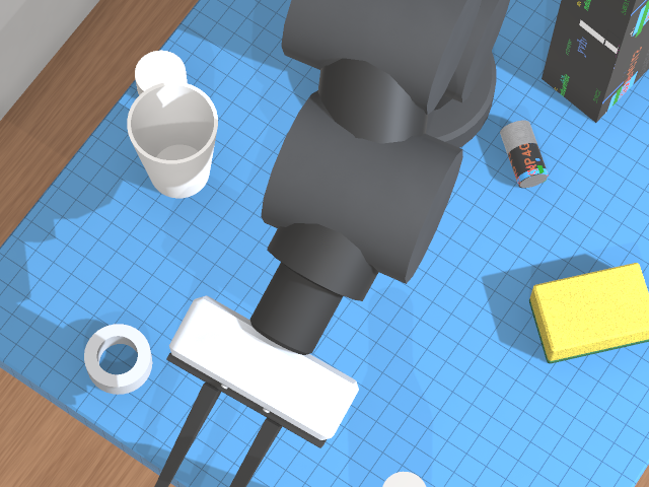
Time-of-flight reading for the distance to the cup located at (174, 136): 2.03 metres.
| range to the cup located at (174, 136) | 2.03 metres |
